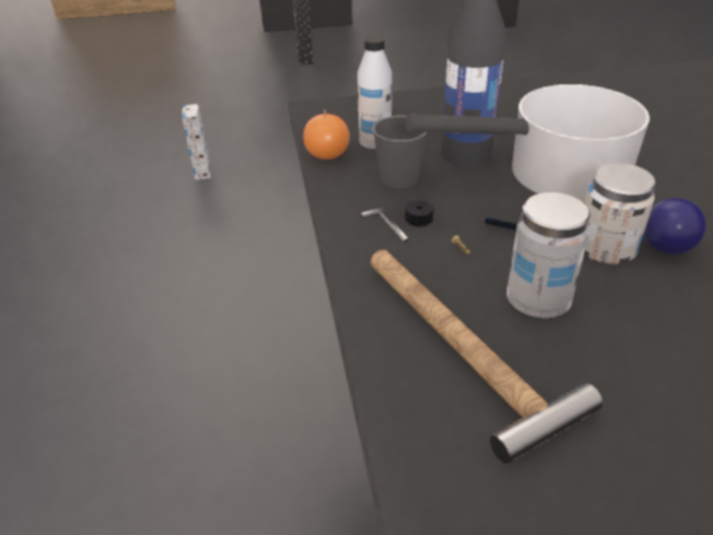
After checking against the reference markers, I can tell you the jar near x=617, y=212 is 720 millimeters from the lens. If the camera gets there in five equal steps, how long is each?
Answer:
That would be 144 millimeters.
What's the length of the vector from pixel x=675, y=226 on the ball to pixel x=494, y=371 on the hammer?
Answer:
It comes to 304 millimeters.
